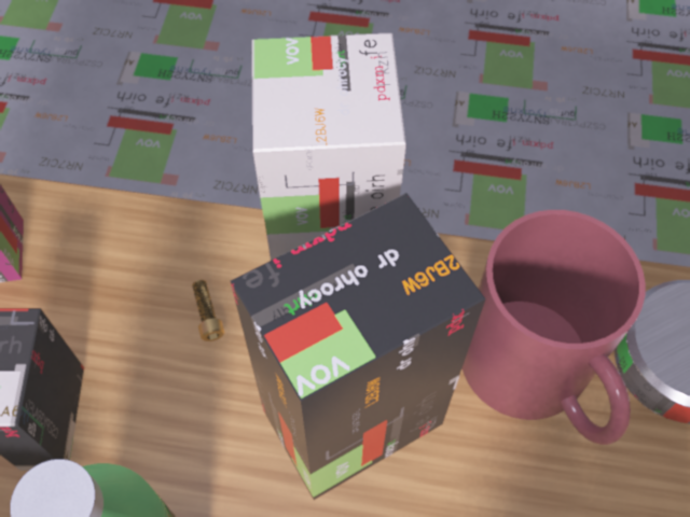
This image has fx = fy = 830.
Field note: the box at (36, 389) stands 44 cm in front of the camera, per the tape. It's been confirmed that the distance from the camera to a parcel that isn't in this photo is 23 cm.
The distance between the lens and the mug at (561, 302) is 53 cm.
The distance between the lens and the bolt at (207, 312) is 53 cm.
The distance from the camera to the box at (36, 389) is 44 cm.
